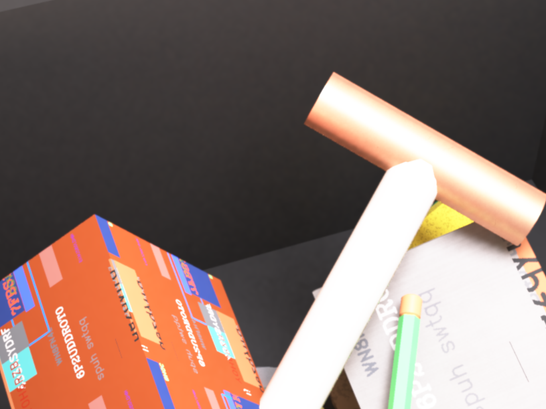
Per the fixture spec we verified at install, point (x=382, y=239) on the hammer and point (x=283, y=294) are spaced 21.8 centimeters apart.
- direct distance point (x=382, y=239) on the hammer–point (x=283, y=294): 21.8 centimeters.
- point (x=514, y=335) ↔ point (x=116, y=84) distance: 27.5 centimeters.
